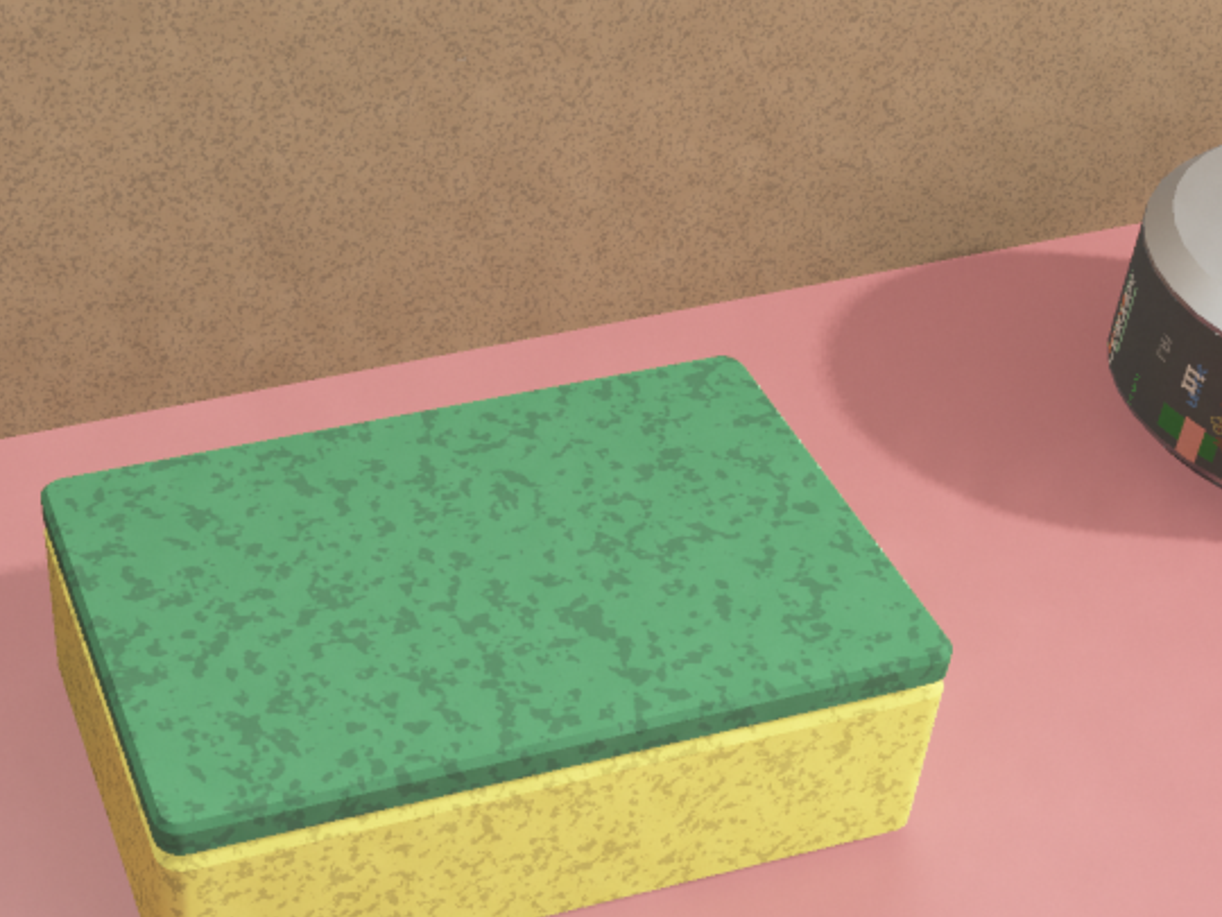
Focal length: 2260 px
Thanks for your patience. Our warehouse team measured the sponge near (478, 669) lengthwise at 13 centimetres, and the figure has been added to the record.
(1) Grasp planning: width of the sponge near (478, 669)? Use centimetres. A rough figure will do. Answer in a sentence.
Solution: The width of the sponge near (478, 669) is 9 centimetres.
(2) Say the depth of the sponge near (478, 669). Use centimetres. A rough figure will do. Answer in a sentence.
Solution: The depth at the sponge near (478, 669) is 34 centimetres.
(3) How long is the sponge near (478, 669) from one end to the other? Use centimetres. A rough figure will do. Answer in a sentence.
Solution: The longest visible dimension of the sponge near (478, 669) is 13 centimetres.
